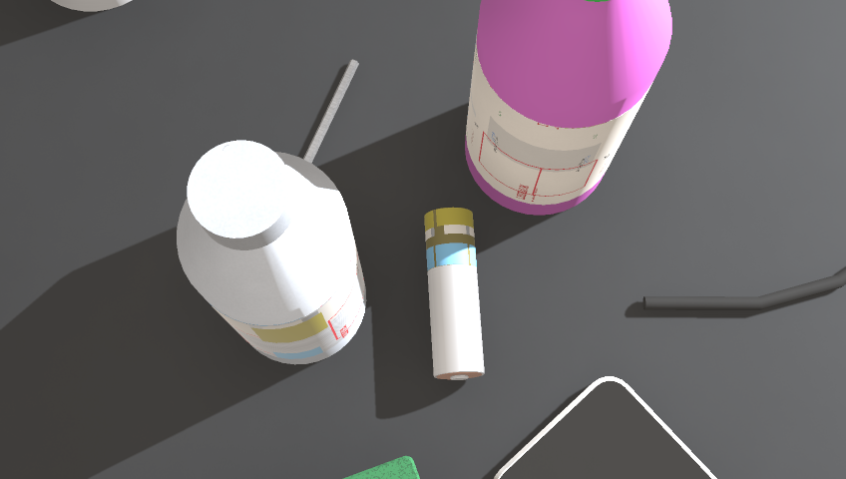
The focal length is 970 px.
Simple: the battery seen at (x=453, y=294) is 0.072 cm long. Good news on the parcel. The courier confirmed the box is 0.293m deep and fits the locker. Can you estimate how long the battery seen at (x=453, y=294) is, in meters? That 0.072 cm doesn't fit this picture. I'd estimate 0.072m.
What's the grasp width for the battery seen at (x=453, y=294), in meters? 0.02m
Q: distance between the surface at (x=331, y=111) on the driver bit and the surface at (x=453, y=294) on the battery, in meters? 0.106m
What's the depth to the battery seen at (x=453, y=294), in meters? 0.397m
